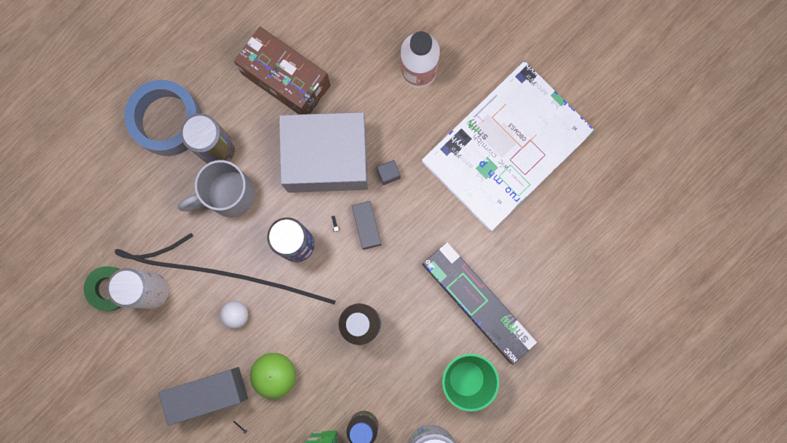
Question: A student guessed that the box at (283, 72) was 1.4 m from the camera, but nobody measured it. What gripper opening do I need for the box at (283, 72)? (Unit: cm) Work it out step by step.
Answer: Distance ≈ 136.5 cm
Edges: (268, 93), (297, 52)
Apparent size = sqrt((297 - 268)^2 + (93 - 52)^2) = 50 px
Focal length ≈ 960 px
Real size = distance * apparent size / focal length = 136.5 * 50 / 960 = 7.1 cm
